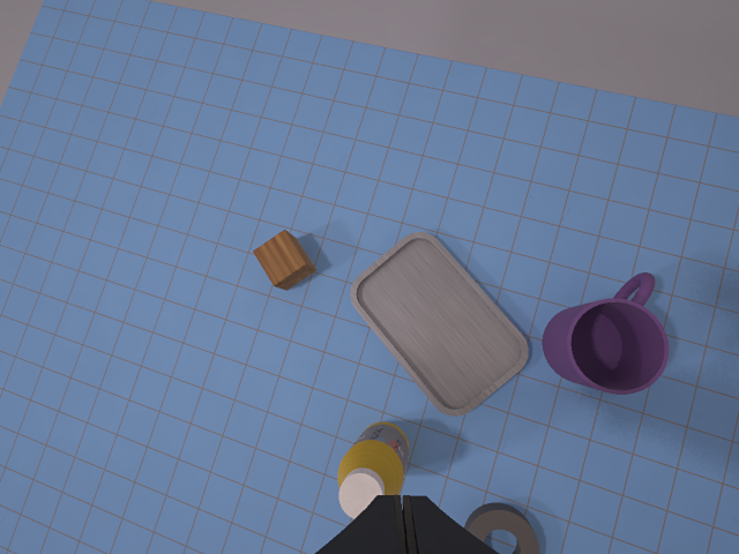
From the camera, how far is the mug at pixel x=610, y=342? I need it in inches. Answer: About 16.7 inches
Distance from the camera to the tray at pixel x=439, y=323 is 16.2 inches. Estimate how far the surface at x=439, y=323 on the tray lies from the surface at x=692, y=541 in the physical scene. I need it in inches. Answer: About 10.3 inches
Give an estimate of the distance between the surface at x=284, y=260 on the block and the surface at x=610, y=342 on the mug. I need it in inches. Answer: About 11.5 inches
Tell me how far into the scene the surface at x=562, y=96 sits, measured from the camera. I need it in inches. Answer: About 16.8 inches
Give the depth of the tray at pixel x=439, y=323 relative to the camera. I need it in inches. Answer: 16.2 inches
